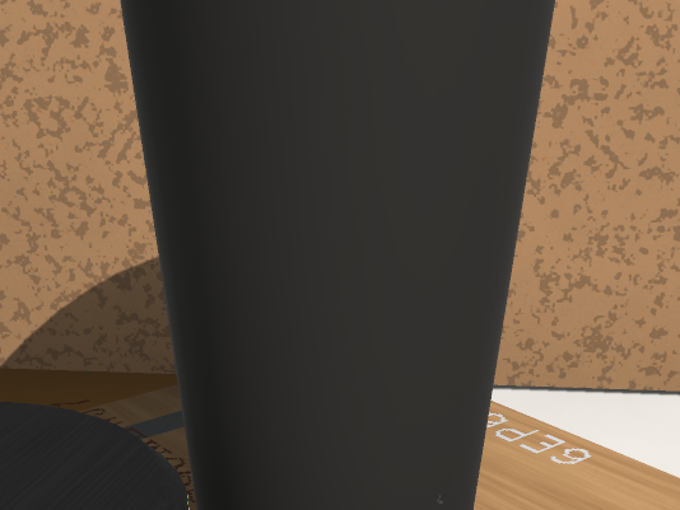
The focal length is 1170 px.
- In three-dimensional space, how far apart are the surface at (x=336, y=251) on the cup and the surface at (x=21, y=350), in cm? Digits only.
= 17.3
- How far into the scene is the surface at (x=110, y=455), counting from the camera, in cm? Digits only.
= 19.6
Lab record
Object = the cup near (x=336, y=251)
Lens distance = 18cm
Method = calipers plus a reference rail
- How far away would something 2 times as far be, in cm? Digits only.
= 36
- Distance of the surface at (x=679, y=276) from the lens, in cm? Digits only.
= 30.2
